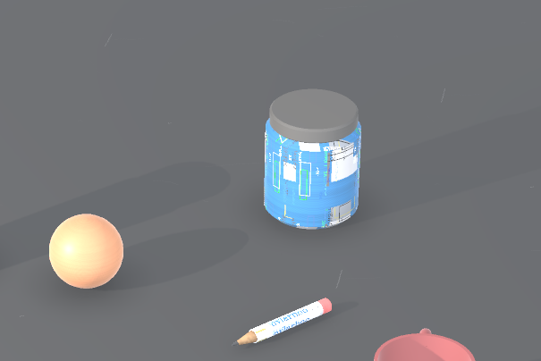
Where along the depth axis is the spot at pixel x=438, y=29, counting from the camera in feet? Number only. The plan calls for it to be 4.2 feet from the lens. 8.1
